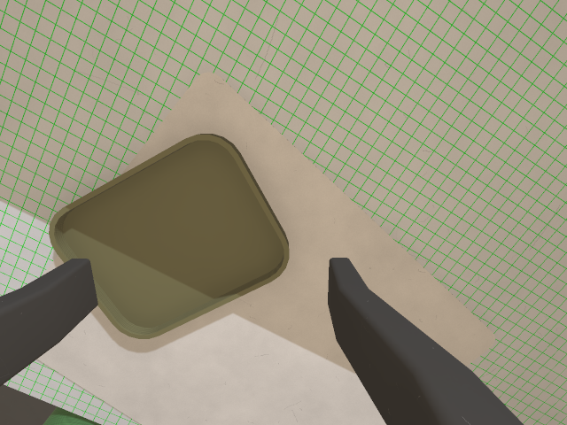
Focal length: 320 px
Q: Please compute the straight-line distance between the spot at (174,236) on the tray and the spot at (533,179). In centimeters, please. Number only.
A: 27
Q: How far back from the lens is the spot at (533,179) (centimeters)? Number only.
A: 23
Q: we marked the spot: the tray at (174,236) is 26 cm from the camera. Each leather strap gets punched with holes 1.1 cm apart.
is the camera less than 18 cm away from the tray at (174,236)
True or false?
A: false
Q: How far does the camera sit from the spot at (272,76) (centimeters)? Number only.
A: 23
